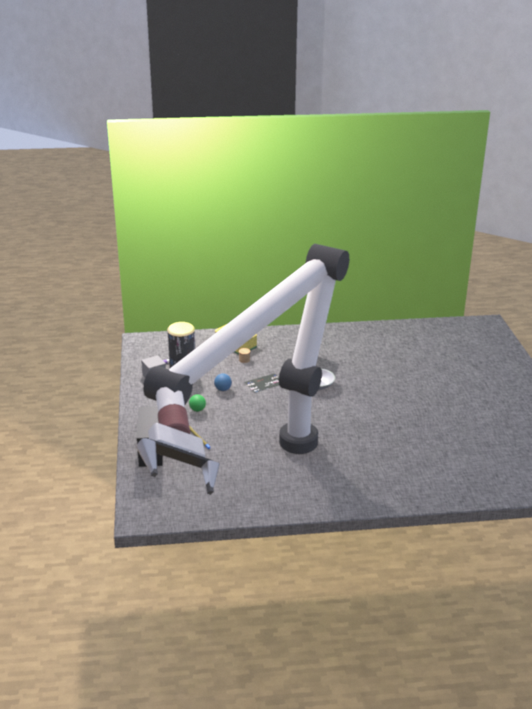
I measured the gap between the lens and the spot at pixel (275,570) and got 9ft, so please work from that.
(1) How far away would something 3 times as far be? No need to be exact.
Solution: 27ft
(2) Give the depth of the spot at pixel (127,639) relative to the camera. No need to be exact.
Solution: 8ft
